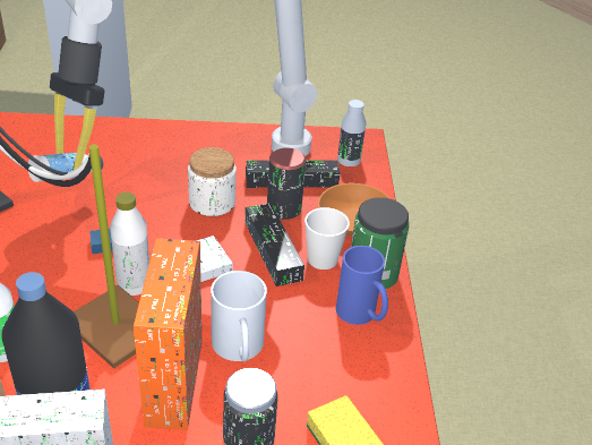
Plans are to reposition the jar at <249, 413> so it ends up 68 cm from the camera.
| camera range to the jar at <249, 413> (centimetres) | 99.2 |
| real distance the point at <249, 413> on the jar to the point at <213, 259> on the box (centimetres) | 38.8 |
